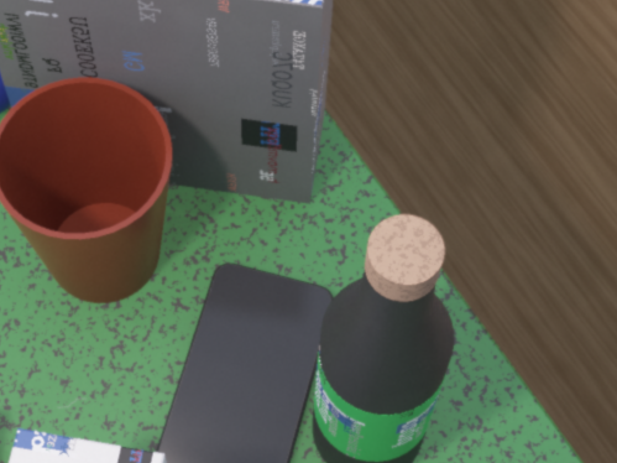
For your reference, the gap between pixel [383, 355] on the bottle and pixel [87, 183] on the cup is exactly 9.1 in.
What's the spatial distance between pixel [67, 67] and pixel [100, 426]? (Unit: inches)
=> It comes to 6.8 in.
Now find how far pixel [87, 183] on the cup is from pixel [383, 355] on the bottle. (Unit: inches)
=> I get 9.1 in.
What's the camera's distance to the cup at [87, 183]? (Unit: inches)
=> 28.3 in from the camera.
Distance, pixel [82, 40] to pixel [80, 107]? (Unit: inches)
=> Straight line: 1.8 in.
